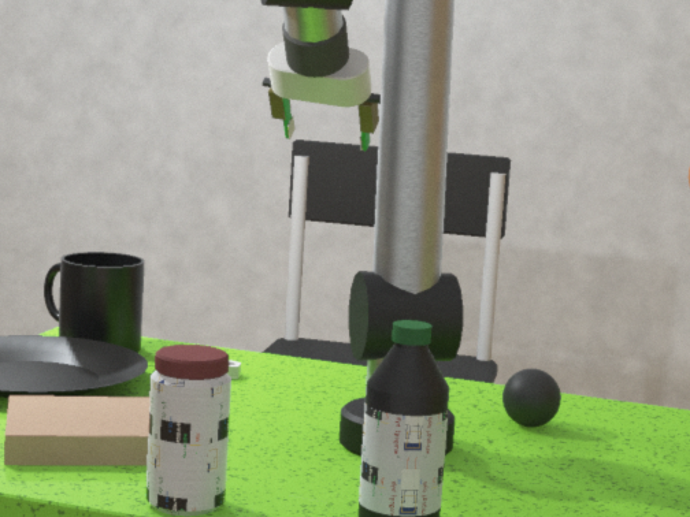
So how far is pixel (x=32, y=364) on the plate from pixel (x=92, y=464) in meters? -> approximately 0.33m
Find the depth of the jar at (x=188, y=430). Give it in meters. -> approximately 1.25m
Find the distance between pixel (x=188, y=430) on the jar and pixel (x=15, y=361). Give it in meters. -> approximately 0.49m
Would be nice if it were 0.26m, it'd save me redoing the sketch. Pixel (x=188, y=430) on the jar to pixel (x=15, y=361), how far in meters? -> approximately 0.49m
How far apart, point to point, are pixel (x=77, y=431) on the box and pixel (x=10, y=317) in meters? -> approximately 2.82m
